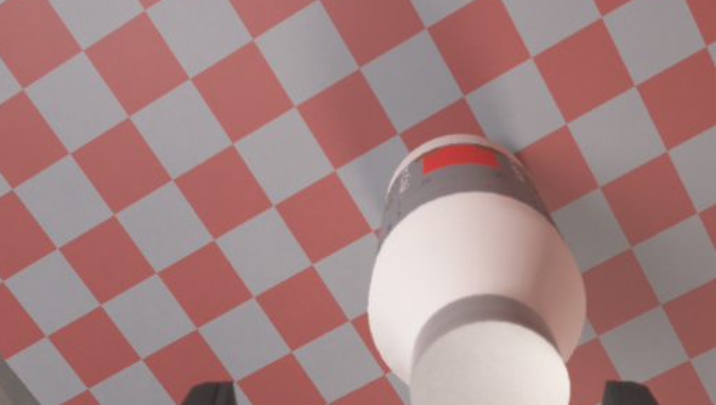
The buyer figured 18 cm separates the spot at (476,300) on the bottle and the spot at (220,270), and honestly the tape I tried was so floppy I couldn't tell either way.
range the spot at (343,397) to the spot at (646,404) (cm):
17.5
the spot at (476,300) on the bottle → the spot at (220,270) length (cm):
14.8
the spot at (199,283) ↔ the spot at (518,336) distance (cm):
16.5
